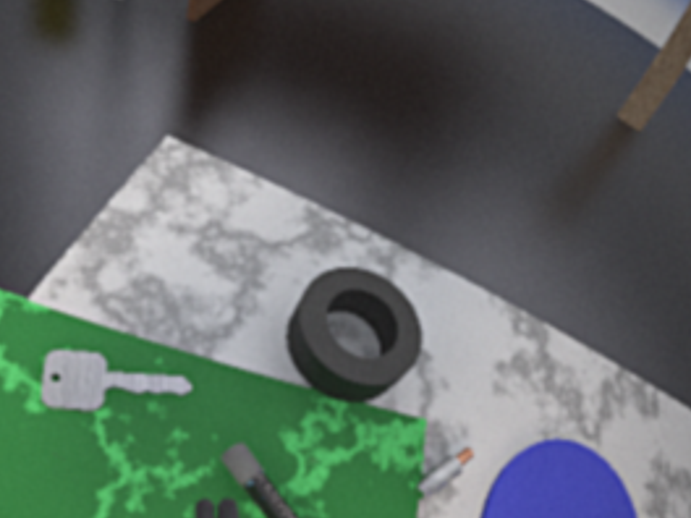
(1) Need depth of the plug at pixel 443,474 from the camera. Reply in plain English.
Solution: The distance between the lens and the plug at pixel 443,474 is 20.8 centimeters.
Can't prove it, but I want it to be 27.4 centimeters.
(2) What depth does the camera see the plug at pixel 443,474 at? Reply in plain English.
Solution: The camera sees the plug at pixel 443,474 at a depth of 20.8 centimeters.
